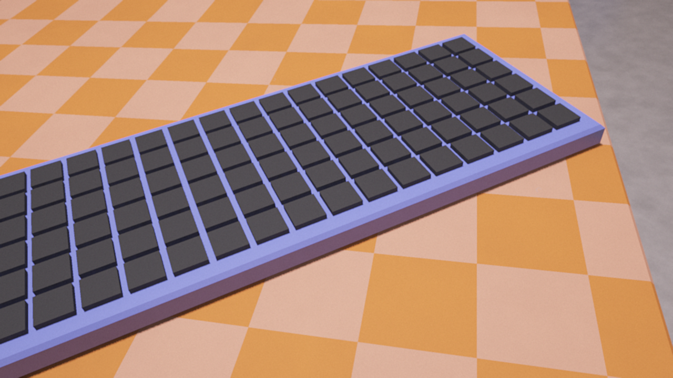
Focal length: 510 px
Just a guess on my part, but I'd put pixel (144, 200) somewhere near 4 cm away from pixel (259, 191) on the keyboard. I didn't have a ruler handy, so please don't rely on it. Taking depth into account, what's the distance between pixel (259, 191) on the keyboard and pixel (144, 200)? Approximately 5.8 cm
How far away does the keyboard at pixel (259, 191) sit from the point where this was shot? Approximately 25.6 cm
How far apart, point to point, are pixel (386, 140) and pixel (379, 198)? Approximately 4.2 cm
